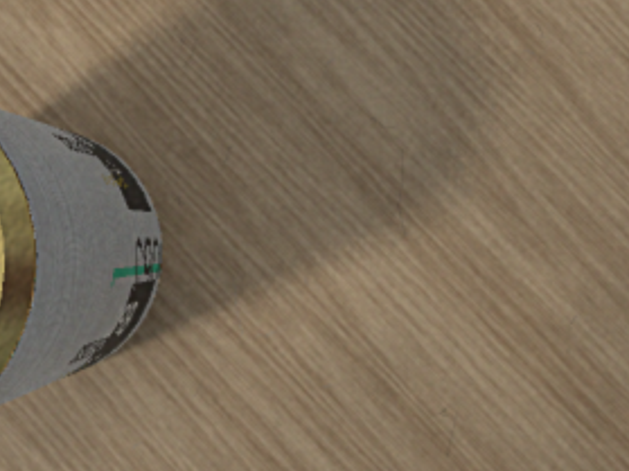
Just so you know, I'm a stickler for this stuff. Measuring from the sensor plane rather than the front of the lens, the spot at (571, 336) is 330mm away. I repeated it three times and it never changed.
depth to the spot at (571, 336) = 330mm
